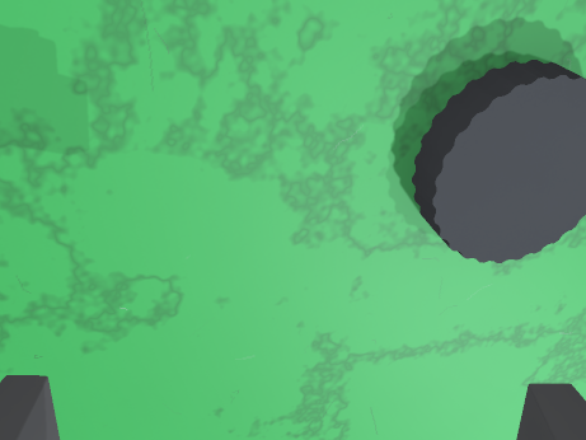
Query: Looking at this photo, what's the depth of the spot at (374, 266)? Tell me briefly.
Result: Approximately 20.6 cm.
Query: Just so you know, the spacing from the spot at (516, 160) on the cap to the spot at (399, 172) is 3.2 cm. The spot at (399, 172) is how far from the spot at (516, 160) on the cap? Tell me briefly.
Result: The answer is 3.2 cm.
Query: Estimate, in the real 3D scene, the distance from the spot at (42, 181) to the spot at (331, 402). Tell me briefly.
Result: Straight line: 12.9 cm.
